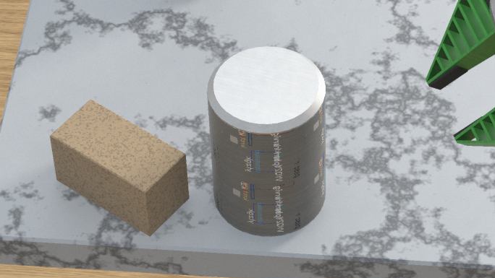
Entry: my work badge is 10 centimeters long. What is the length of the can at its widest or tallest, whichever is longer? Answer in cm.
13 centimeters
